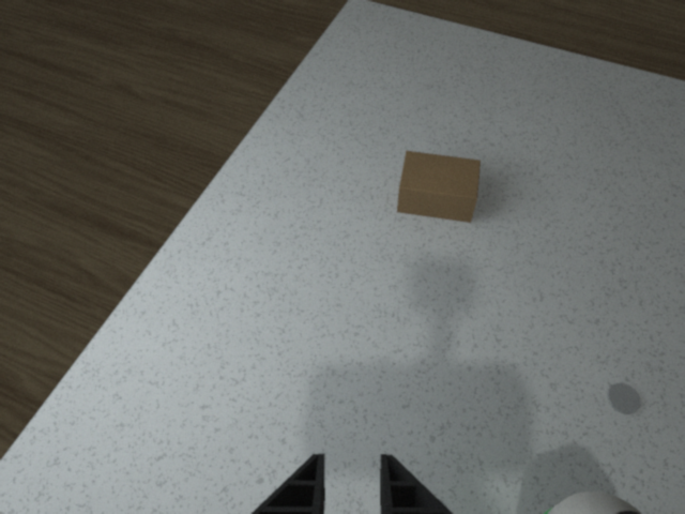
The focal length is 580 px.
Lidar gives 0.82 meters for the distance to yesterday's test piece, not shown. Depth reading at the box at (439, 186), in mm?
Roughly 511 mm.
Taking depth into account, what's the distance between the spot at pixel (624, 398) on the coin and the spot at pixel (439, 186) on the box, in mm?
Roughly 223 mm.
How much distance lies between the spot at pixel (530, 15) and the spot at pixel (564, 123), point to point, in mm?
Roughly 1879 mm.
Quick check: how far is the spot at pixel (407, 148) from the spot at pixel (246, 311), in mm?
Roughly 234 mm.
